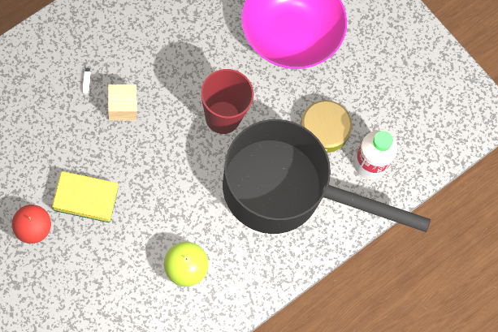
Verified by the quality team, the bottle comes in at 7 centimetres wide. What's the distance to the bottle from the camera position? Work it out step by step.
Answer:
True size ≈ 7.0 cm (from the question)
Edges: (360, 145), (390, 163)
Size in pixels = sqrt((390 - 360)^2 + (163 - 145)^2) = 35 px
Focal length ≈ 1240 px
Depth = focal length * true size / size in pixels = 1240 * 7.0 / 35 = 248.0 cm
